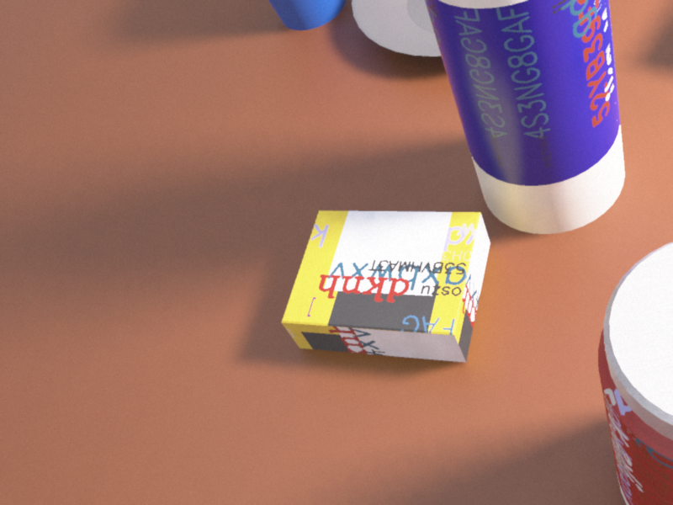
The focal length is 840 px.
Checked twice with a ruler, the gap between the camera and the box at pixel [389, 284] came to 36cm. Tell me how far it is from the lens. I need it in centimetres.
36 cm.
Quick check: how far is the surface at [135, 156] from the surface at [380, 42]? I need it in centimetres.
16.3 cm.
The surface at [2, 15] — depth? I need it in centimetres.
66.7 cm.
